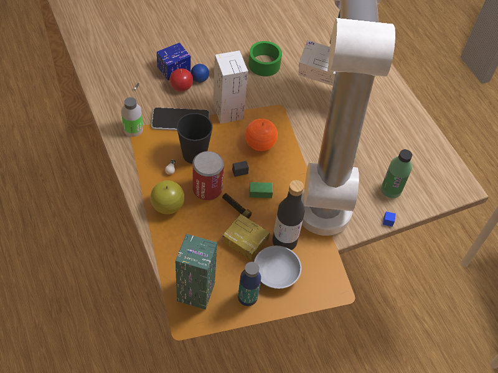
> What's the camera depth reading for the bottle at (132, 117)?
It's about 1.76 m away.
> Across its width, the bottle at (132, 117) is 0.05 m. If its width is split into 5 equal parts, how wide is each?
That would be 0.01 m.
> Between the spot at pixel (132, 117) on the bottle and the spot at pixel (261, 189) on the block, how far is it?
I get 0.39 m.
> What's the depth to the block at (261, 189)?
It's 1.79 m away.
